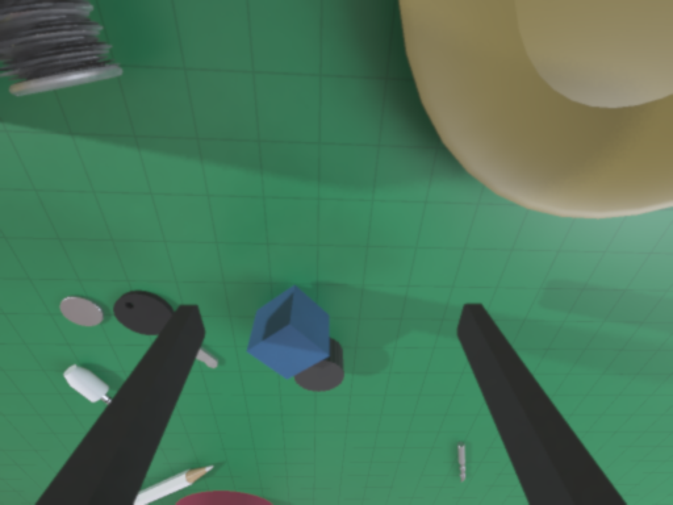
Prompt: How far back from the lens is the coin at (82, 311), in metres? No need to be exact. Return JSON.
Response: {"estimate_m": 0.15}

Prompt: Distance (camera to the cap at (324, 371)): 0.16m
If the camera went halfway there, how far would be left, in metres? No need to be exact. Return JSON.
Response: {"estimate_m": 0.08}

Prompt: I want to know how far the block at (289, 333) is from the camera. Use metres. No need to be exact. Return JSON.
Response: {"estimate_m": 0.13}

